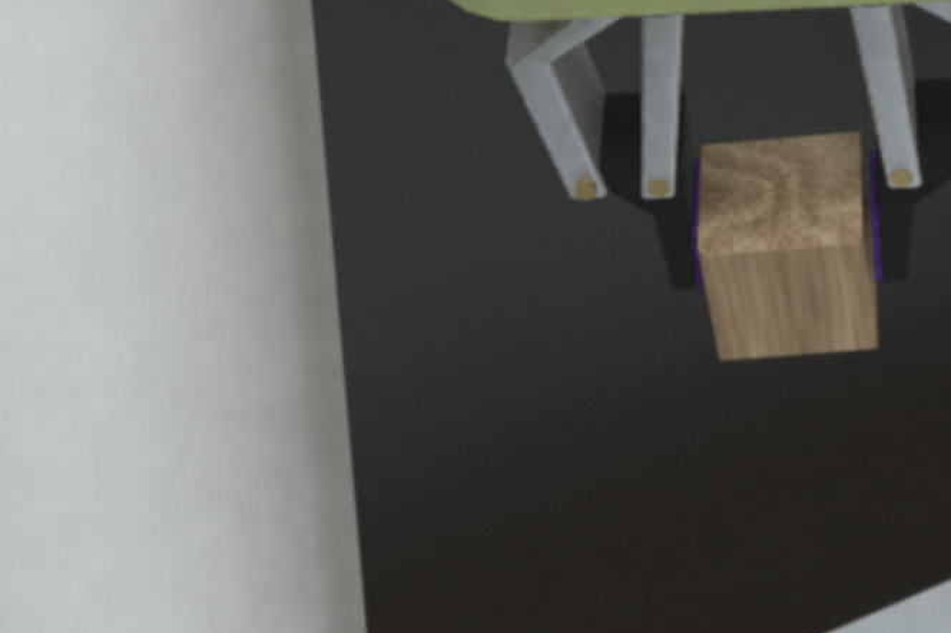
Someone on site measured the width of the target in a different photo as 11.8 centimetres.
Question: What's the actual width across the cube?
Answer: That'd be about 3.6 centimetres.

